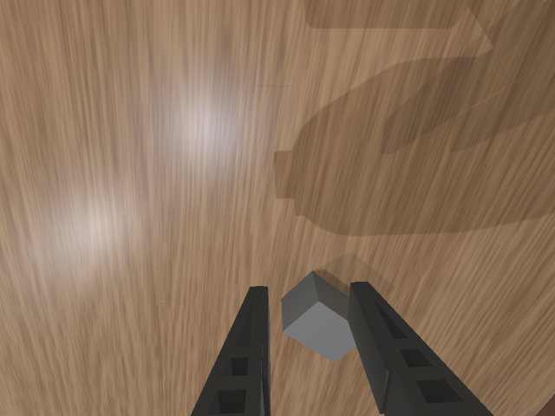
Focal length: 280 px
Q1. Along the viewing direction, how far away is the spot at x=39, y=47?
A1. about 0.114 m

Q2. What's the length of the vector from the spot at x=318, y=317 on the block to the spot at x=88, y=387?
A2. about 0.182 m

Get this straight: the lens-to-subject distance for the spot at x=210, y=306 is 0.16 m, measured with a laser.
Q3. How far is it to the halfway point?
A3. 0.08 m

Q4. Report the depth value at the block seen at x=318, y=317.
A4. about 0.135 m

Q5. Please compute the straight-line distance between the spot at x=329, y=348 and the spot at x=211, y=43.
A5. about 0.149 m

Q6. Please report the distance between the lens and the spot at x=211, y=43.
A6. about 0.106 m

